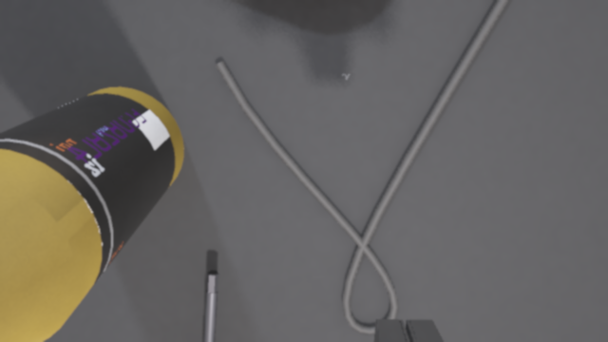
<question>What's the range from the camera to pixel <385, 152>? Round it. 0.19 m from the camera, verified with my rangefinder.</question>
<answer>0.19 m</answer>
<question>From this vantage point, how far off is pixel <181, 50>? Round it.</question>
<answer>0.18 m</answer>
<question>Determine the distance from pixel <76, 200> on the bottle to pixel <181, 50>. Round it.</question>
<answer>0.08 m</answer>
